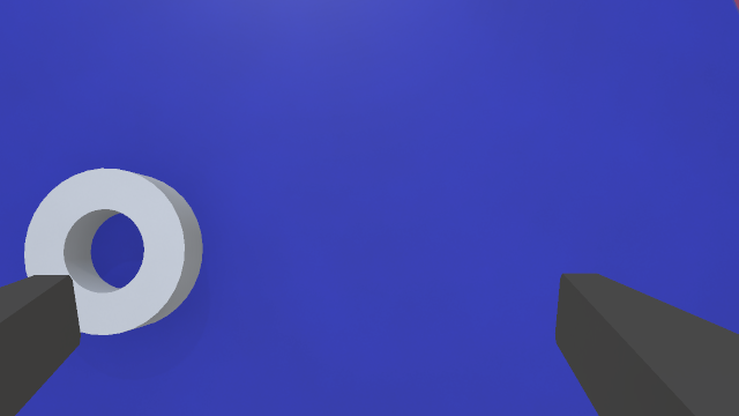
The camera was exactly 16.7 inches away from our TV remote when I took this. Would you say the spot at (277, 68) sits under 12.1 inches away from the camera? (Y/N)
Y
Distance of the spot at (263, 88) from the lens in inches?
around 9.5 inches
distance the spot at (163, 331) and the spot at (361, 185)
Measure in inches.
around 4 inches
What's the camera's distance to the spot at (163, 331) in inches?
around 9.4 inches
